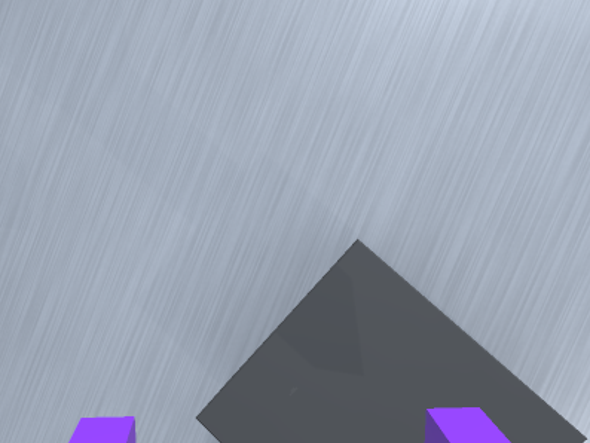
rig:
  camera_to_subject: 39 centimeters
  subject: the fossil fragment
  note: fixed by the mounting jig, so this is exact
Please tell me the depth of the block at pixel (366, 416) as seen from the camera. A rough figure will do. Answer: The camera depth at the block at pixel (366, 416) is 11 centimeters.
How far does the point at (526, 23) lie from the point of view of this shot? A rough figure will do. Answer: In camera coordinates, the point at (526, 23) has a depth of 14 centimeters.
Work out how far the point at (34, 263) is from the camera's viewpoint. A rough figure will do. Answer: Relative to the camera, the point at (34, 263) sits at a depth of 15 centimeters.
